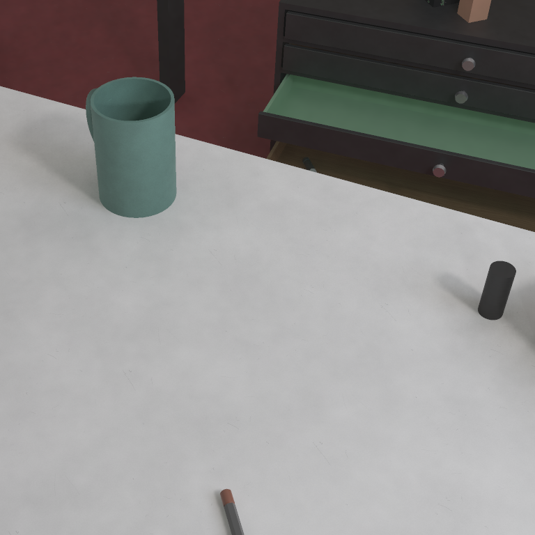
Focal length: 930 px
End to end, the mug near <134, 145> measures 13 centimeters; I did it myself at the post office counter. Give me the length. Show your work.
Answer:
Actual span = 13.0 cm (given)
So the length is 13.0 cm.
